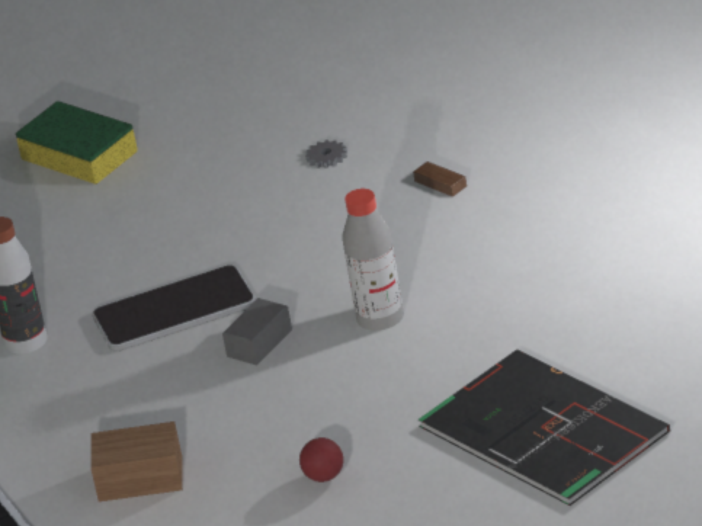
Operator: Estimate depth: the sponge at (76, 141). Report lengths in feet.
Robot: 13.7 feet.
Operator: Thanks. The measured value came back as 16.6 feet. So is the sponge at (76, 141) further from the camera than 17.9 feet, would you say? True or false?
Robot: False.
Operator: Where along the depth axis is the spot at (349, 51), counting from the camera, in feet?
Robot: 17.2 feet.
